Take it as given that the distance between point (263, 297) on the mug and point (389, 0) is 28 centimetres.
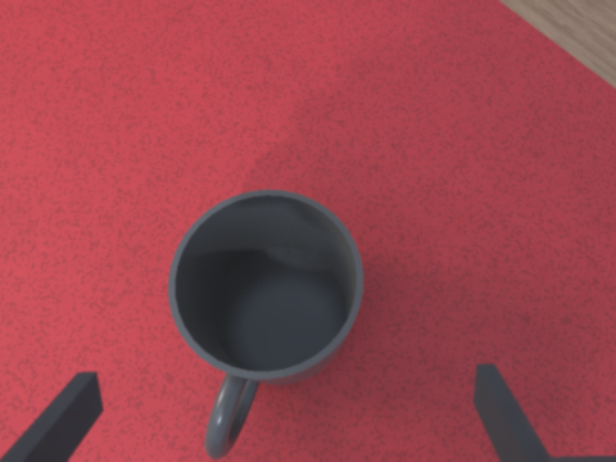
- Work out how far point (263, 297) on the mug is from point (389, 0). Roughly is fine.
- 28 centimetres
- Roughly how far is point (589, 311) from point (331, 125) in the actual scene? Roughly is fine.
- 23 centimetres
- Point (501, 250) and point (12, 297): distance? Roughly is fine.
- 33 centimetres
